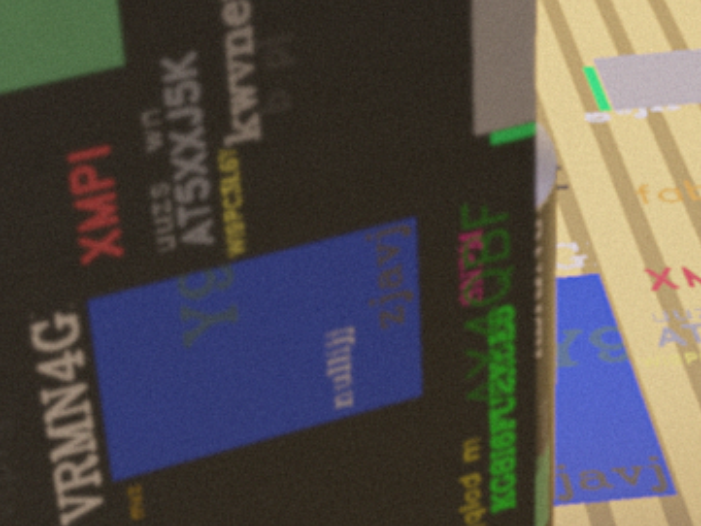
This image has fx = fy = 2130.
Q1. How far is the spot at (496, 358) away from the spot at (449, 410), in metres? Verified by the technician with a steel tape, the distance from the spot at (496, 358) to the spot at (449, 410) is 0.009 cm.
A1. It looks closer to 0.009 metres, so I'd double-check that 0.009 cm.

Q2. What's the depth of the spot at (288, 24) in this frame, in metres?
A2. 0.222 metres.

